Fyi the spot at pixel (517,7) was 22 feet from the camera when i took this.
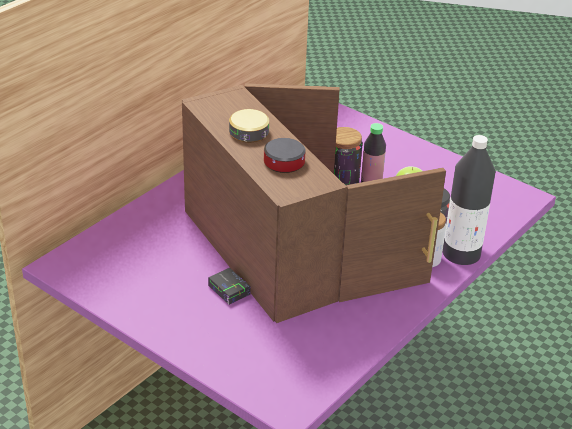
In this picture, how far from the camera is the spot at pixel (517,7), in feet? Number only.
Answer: 22
